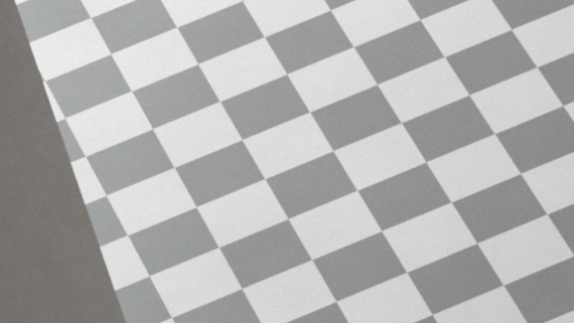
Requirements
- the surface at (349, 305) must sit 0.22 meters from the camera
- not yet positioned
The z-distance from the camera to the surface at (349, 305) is 1.89 meters.
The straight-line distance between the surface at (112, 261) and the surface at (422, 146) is 0.12 meters.
